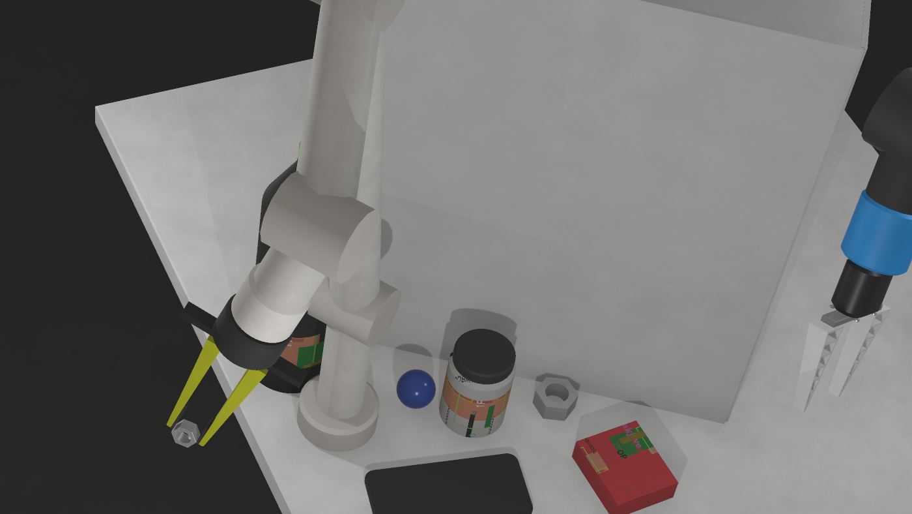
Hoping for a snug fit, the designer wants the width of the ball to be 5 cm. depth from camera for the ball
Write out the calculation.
Actual span ≈ 3.9 cm
Opposite edges: (396, 389), (435, 389)
Span in pixels = 435 − 396 = 39 px
Focal length ≈ 2140 px
Distance = focal length × actual span ÷ span in pixels = 2140 × 3.9 ÷ 39 = 214.0 cm
